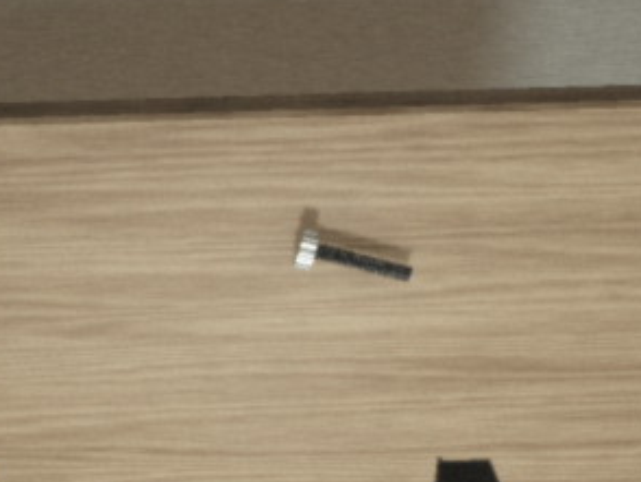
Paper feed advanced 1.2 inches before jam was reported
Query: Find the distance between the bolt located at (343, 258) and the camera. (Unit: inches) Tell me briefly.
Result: Looks like 9.8 inches.
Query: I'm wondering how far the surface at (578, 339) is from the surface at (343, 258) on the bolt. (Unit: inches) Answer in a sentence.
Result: My estimate is 3.8 inches.
